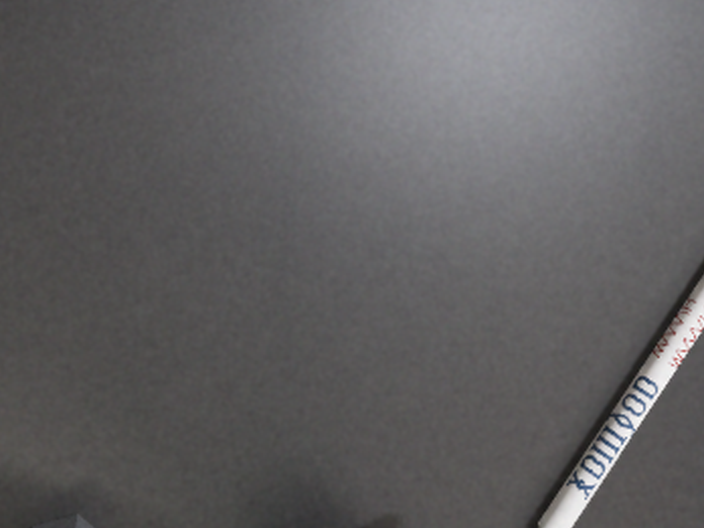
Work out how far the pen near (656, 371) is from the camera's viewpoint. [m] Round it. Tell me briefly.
Close to 0.19 m.
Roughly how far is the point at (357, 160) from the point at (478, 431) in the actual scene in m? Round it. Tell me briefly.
It's about 0.08 m.
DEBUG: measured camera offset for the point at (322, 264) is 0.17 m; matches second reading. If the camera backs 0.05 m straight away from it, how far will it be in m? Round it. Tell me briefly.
Going by the figure you gave, it's 0.22 m.
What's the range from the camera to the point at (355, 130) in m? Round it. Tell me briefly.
It's 0.17 m away.
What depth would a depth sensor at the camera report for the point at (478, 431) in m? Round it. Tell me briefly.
Depth: 0.19 m.
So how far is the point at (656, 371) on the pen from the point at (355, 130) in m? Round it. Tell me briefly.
Straight line: 0.11 m.
